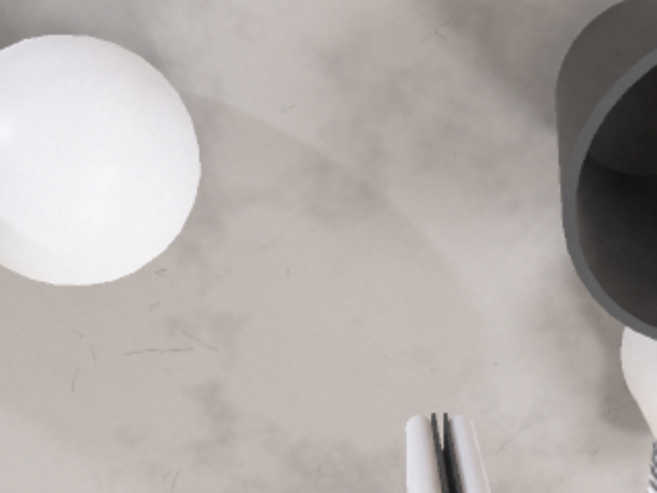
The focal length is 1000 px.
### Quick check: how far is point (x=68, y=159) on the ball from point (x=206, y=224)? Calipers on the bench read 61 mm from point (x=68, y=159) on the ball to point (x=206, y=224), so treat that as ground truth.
I get 61 mm.

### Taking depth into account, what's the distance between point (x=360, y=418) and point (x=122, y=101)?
It comes to 113 mm.

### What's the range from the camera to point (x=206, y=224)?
The camera is 241 mm from point (x=206, y=224).

